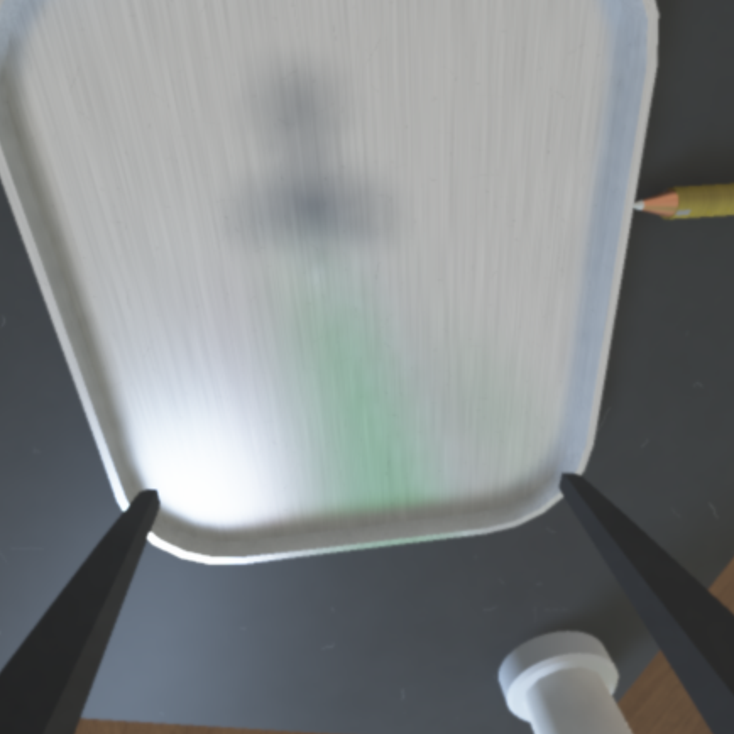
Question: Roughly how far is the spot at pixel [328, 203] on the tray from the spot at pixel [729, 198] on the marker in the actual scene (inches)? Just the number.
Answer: 7.5

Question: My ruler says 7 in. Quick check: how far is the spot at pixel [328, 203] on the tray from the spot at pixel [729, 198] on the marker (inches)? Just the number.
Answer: 7

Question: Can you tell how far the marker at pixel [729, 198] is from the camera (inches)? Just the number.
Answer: 8.6

